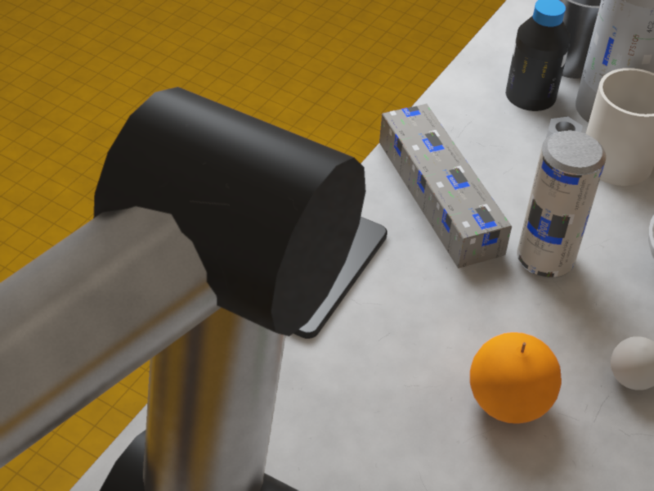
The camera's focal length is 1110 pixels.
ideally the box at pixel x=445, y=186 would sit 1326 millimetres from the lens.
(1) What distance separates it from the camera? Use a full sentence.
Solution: The box at pixel x=445, y=186 is at a depth of 1013 millimetres.
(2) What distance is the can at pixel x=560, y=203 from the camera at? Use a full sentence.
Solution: The distance from the camera to the can at pixel x=560, y=203 is 922 millimetres.
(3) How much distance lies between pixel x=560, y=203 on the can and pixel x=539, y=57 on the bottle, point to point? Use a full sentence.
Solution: The segment joining pixel x=560, y=203 on the can and pixel x=539, y=57 on the bottle has a length of 237 millimetres.
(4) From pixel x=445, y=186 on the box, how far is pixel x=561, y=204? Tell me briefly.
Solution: Straight-line distance, pixel x=445, y=186 on the box to pixel x=561, y=204: 127 millimetres.
